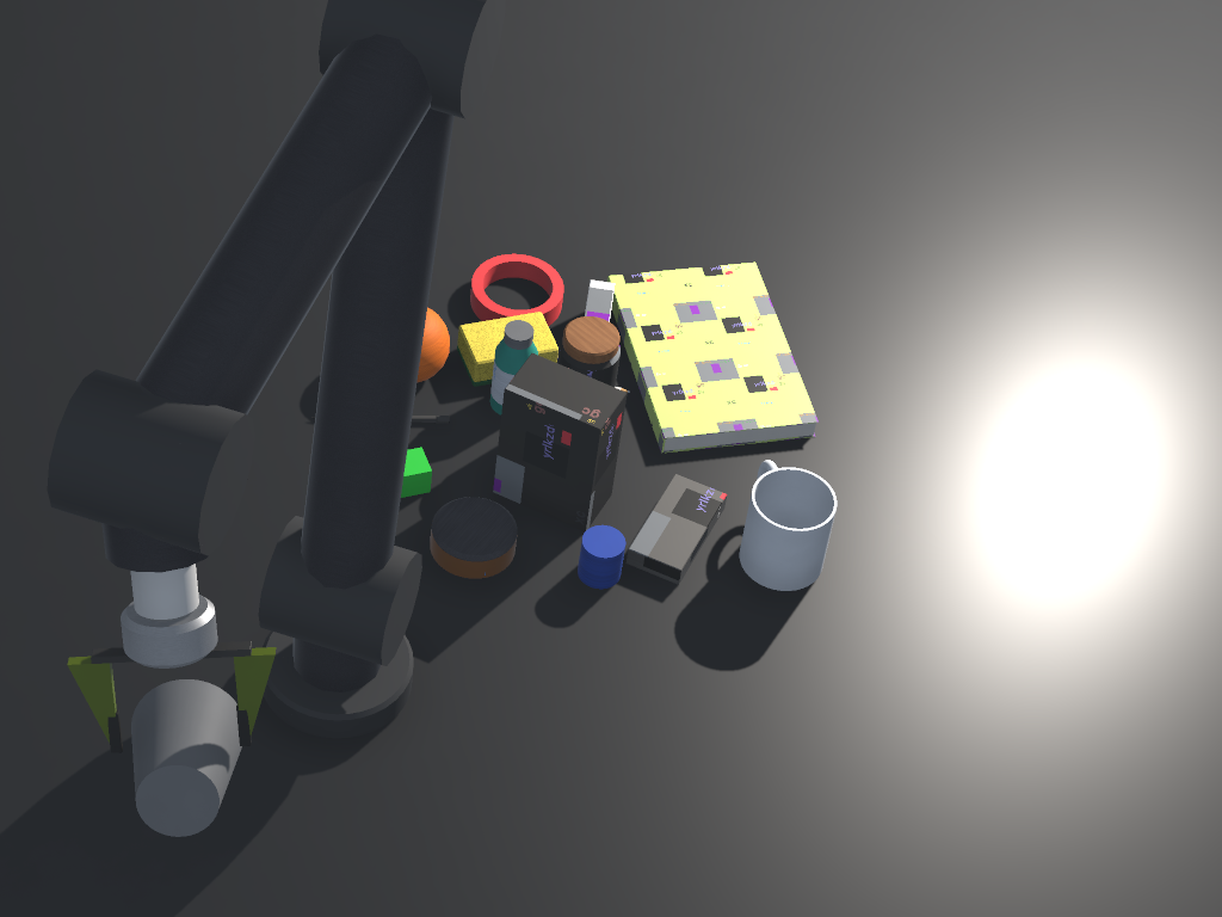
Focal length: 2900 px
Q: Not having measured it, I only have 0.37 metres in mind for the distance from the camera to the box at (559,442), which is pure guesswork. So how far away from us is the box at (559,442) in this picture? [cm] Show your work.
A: Physical span ≈ 12.4 cm
Edge pixels: (501, 418), (615, 466)
Span in the image = √((615 − 501)² + (466 − 418)²) = 124 px
Distance = focal length × physical span / span in the image = 2900 × 12.4 / 124 = 290.0 cm
